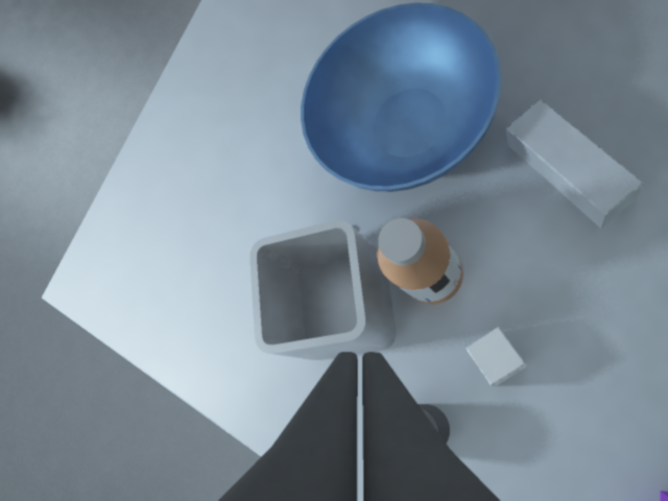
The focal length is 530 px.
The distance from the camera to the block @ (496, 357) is 15.2 in.
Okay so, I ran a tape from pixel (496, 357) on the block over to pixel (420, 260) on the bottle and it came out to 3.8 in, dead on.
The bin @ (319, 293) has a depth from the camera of 19.2 in.
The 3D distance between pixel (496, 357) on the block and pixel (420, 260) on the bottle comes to 3.8 in.
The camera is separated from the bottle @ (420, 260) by 14.2 in.
